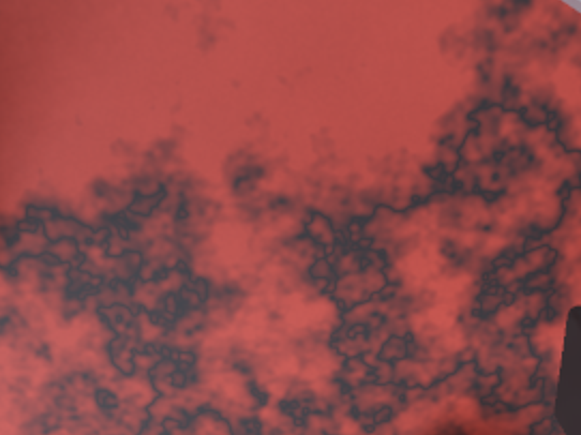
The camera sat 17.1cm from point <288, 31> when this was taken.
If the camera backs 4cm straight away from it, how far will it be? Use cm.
That comes to 21.1cm.
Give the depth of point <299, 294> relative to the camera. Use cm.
19.1cm from the camera.
